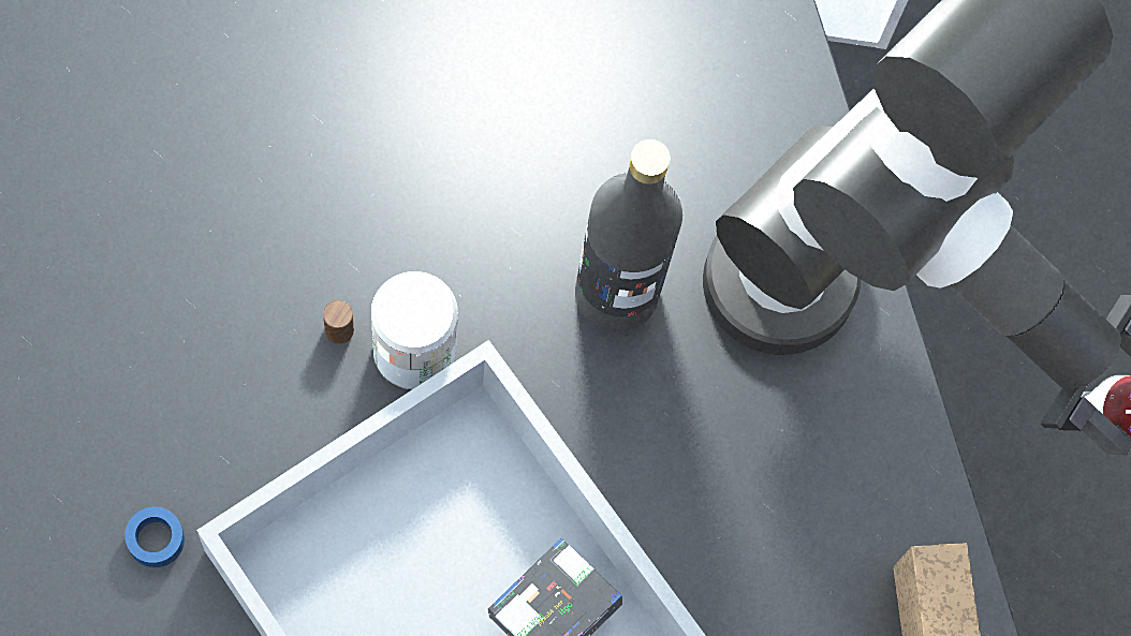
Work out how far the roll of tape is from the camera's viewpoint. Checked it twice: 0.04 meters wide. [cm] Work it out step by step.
True size: about 4.0 cm (as stated)
Edges: (129, 550), (179, 524)
Apparent size = sqrt((179 - 129)^2 + (550 - 524)^2) = 56 px
Focal length: about 2230 px
Distance = focal length * true size / apparent size = 2230 * 4.0 / 56 = 159.3 cm
